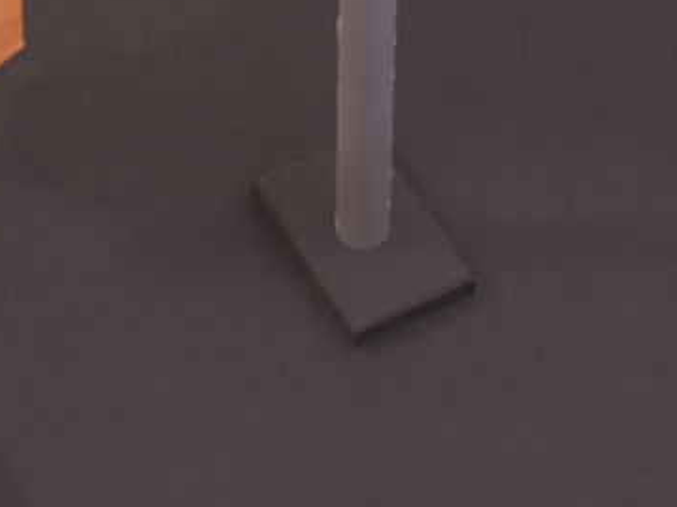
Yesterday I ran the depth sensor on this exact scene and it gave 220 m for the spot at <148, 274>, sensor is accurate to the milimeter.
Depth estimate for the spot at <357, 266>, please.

221 cm

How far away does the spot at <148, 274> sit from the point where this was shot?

Roughly 223 cm. The 220 m figure must have the wrong number or unit.

